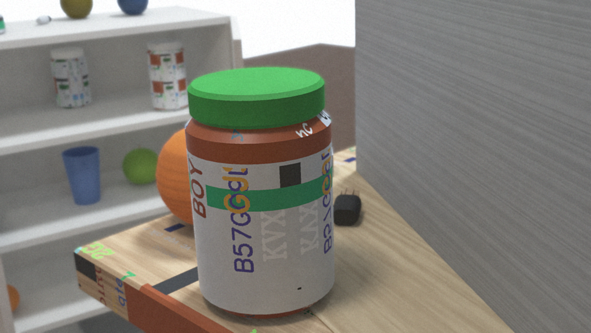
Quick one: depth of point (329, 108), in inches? I'd say 168.2 in.
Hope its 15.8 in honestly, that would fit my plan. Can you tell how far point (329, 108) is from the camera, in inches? It's 168.2 in away.
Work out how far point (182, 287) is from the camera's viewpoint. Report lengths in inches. About 14.3 in.
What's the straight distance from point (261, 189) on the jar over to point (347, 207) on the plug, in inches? About 5.1 in apart.
